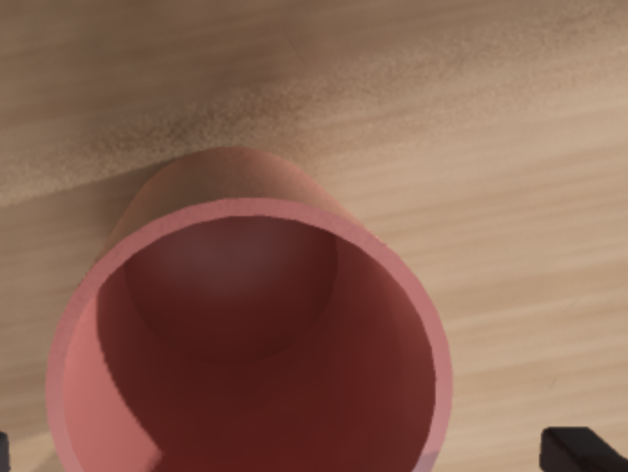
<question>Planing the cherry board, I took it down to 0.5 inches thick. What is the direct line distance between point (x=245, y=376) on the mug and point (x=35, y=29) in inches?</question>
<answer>About 4.7 inches.</answer>
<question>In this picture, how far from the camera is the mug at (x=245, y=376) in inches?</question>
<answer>About 8.4 inches.</answer>
